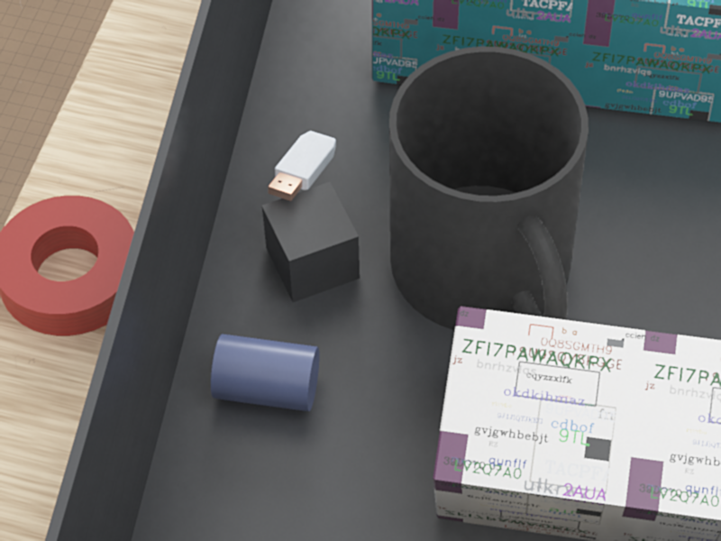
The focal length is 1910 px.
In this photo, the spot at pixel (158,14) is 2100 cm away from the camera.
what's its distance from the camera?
That 2100 cm doesn't fit this picture. I'd estimate 100.9 cm.

